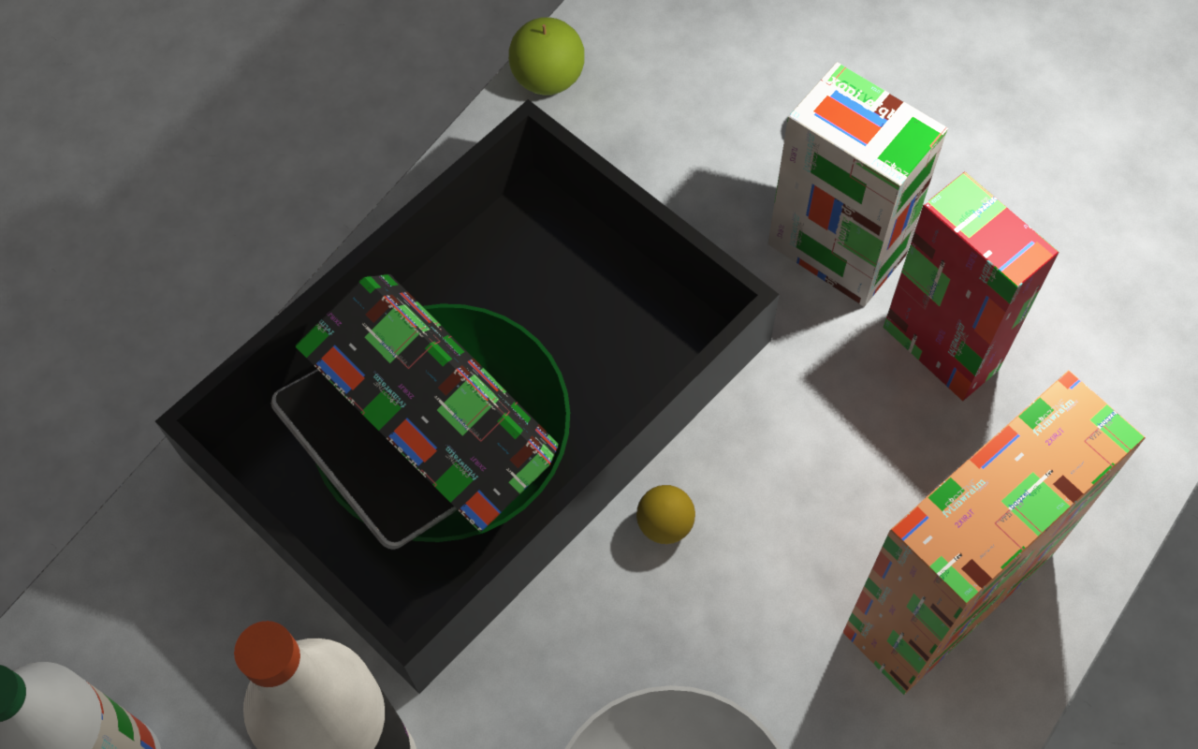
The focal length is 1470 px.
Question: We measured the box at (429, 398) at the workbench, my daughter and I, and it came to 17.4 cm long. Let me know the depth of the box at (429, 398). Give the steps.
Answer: Physical span = 17.4 cm (from the question)
Edge pixels: (337, 304), (521, 491)
Span in the image = √((521 − 337)² + (491 − 304)²) = 262 px
Distance = focal length × physical span / span in the image = 1470 × 17.4 / 262 = 97.6 cm
